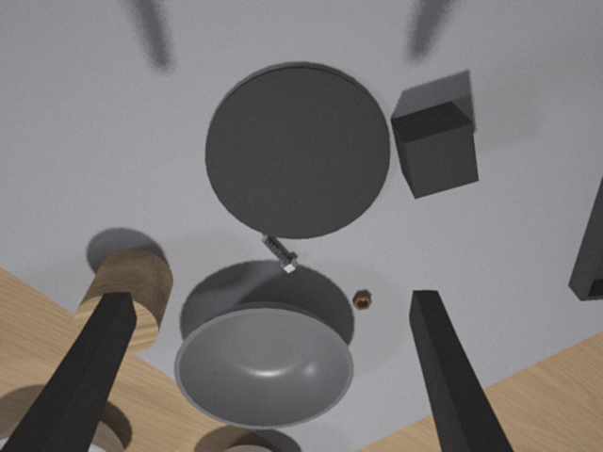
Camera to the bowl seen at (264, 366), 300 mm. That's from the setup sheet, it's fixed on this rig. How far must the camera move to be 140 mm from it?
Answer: 160 mm
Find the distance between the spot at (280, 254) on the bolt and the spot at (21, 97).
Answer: around 142 mm
